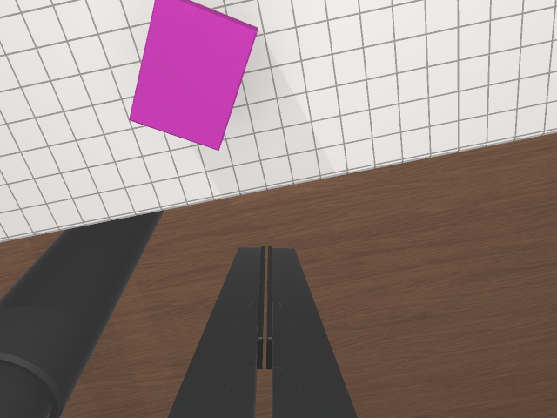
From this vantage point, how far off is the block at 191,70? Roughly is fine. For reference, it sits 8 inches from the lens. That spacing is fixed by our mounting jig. 8 inches
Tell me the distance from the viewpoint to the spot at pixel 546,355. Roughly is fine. Roughly 62 inches
